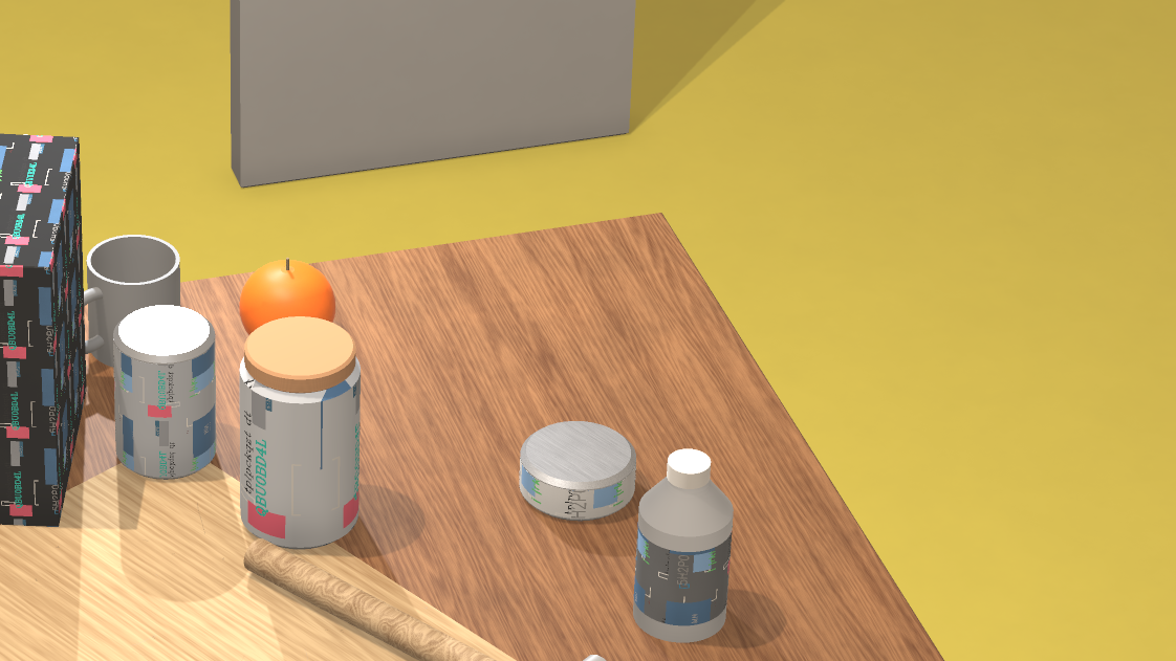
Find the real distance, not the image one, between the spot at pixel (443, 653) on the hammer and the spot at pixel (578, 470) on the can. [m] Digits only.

0.22

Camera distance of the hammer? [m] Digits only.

3.12

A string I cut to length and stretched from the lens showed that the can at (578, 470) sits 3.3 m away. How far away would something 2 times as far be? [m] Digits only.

6.6

